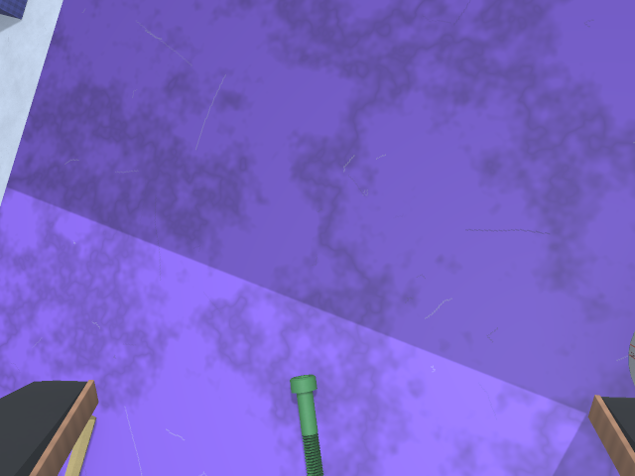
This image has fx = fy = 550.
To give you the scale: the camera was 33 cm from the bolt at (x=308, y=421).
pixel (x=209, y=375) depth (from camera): 36.9 cm
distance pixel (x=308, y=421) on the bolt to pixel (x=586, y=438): 15.5 cm
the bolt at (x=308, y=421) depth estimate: 33 cm
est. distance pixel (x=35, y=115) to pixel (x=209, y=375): 24.7 cm
